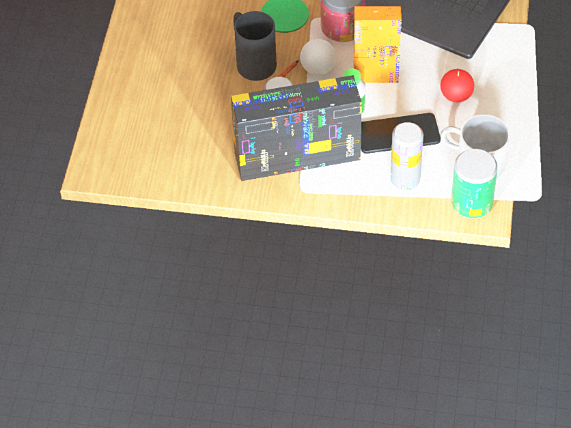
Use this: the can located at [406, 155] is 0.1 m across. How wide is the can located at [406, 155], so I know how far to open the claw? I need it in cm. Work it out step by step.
Actual size = 10.0 cm (from the question)
So the width is 10.0 cm.
